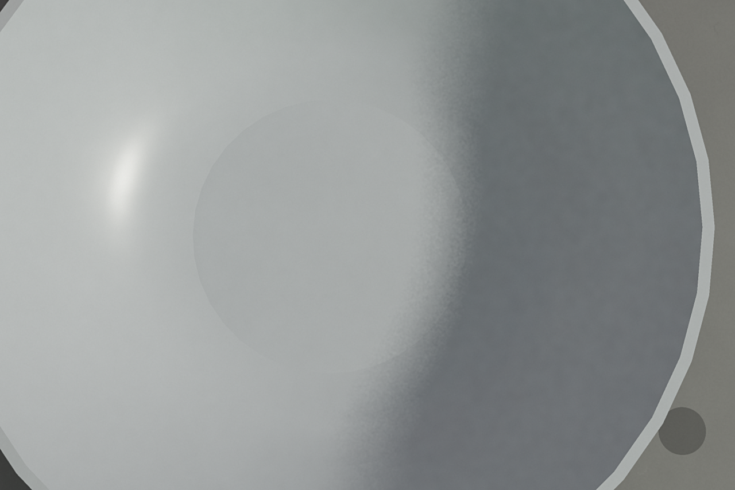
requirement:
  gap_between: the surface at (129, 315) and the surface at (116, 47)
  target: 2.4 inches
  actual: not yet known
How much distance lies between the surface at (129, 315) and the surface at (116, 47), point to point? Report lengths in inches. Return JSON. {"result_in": 2.9}
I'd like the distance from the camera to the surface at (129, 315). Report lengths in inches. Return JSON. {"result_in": 12.6}
